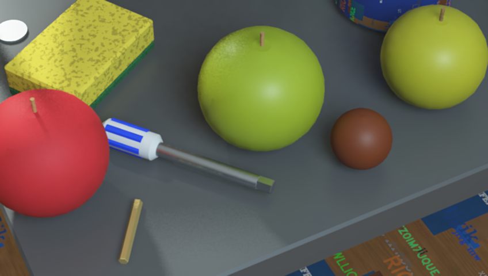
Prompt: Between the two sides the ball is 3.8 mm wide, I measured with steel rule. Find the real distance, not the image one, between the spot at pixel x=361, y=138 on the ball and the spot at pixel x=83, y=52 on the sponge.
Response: 20.2 cm

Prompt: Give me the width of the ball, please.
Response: 3.8 mm can't be right. It looks like about 3.8 cm.

